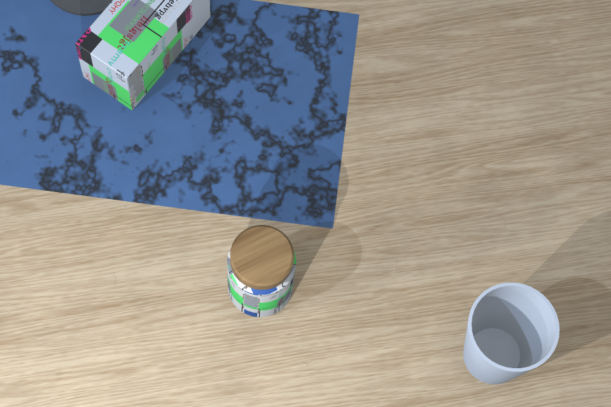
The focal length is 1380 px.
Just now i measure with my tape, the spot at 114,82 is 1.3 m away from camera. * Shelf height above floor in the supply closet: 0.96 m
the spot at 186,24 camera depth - 1.32 m
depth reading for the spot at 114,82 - 1.3 m
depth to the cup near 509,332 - 1.27 m
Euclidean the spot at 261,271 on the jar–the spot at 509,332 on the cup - 0.25 m
